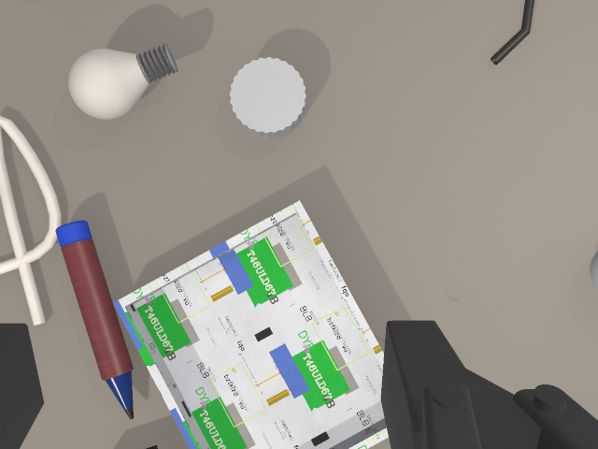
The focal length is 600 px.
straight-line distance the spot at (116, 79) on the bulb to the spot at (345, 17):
13.2 cm.
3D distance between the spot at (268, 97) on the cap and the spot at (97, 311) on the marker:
14.6 cm.
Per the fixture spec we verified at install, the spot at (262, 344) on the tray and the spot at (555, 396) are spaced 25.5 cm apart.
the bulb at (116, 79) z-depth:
30.9 cm.
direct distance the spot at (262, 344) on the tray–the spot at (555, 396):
25.5 cm.
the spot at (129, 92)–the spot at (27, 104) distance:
7.2 cm.
